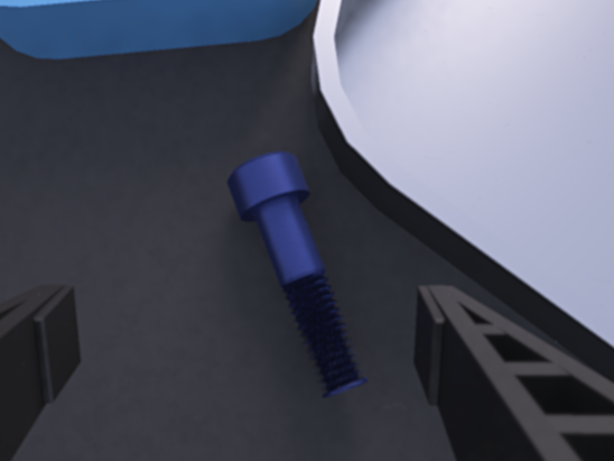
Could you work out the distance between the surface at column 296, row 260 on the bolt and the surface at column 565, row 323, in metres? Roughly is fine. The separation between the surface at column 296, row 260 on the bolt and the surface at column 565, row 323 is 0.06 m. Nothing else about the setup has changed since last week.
0.06 m
